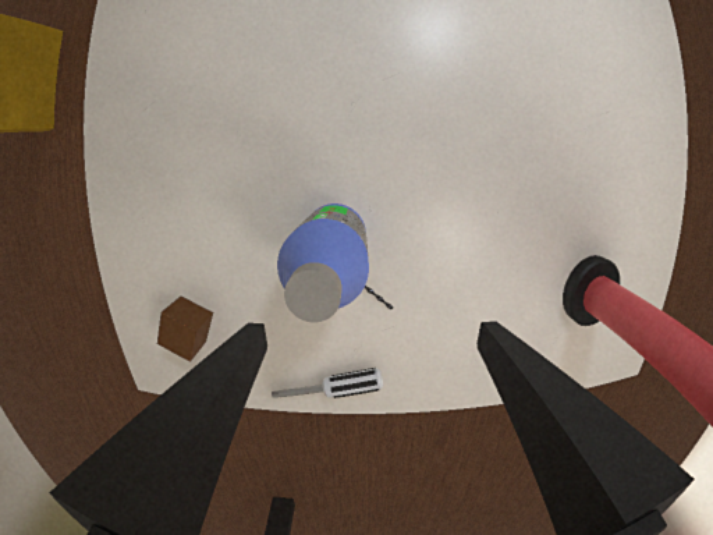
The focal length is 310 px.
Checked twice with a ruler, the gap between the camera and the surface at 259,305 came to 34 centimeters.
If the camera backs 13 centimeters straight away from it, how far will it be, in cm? 47 centimeters
